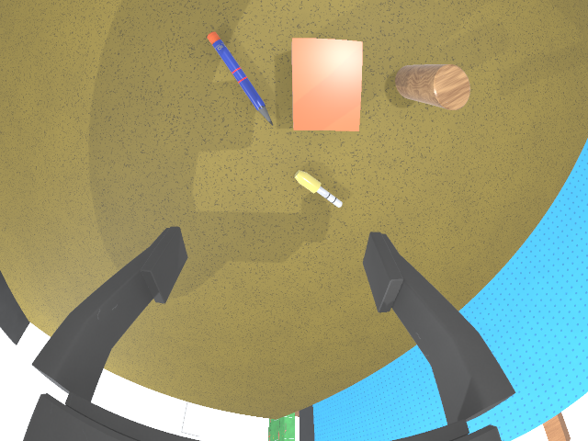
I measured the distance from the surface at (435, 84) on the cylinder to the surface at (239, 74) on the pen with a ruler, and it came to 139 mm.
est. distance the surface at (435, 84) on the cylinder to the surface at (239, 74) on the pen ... 139 mm
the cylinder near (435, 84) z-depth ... 116 mm
